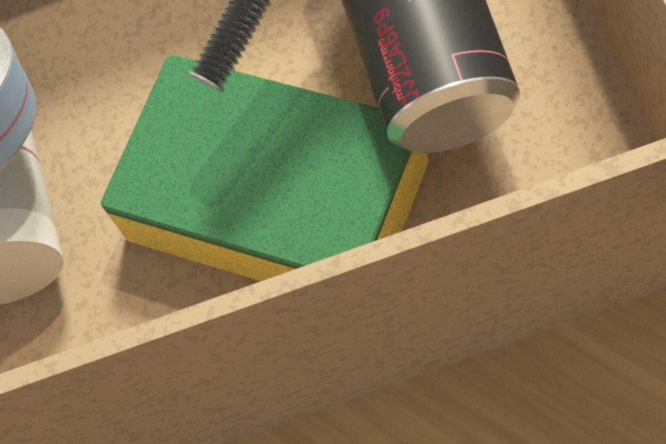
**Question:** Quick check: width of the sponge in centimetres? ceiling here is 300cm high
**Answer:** 8cm

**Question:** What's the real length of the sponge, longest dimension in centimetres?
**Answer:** 11.7cm

